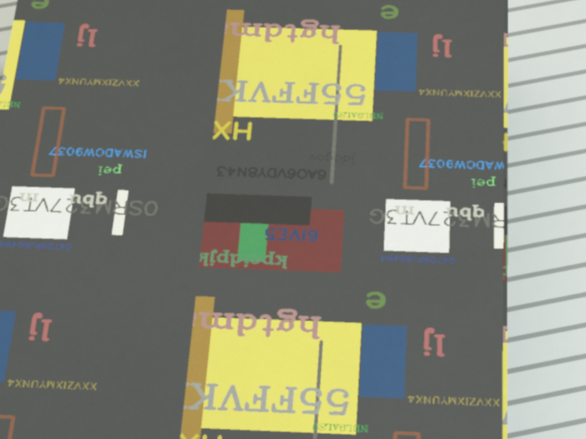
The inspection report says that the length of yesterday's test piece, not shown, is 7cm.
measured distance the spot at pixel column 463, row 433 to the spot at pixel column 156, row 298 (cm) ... 8
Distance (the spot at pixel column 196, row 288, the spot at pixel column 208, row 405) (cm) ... 3
